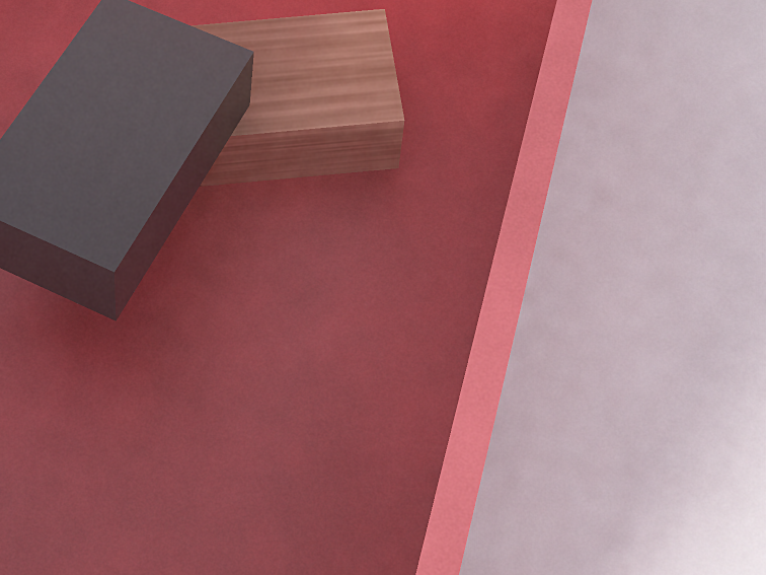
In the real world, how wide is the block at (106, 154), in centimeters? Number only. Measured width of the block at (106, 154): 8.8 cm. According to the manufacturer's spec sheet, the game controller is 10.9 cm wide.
8.8
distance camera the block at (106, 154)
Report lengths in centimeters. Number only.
76
